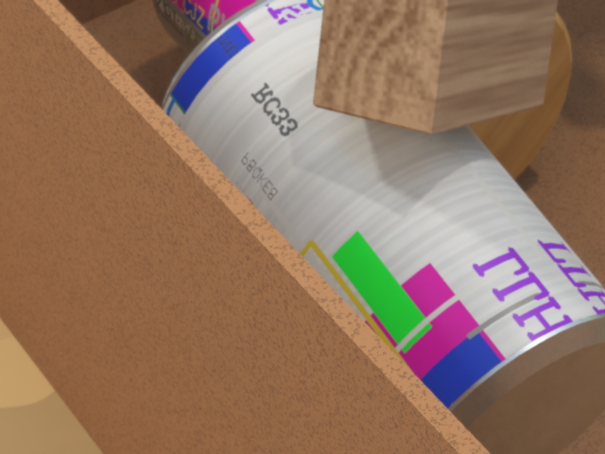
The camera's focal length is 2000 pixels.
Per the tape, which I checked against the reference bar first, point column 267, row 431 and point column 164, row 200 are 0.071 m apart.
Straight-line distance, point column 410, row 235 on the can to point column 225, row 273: 0.111 m.
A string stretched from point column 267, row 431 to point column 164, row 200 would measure 0.071 m.
